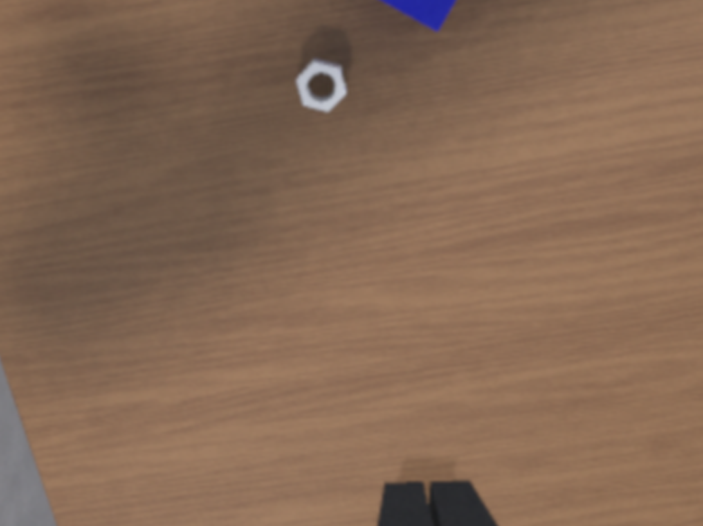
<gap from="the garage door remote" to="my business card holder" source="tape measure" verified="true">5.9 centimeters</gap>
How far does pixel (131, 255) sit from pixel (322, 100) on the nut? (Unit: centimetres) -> About 11.9 centimeters apart.
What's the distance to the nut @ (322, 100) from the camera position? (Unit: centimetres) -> About 37.5 centimeters.
